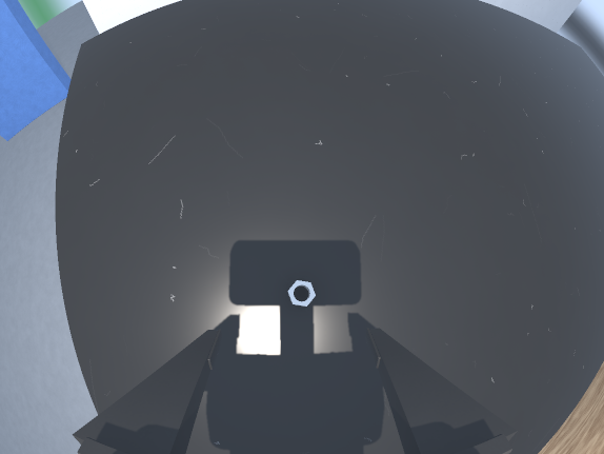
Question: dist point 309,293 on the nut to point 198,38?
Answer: 25.3 centimeters

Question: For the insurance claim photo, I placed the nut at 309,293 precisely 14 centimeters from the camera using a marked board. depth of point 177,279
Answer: 14.1 centimeters

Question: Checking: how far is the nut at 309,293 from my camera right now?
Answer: 14 centimeters

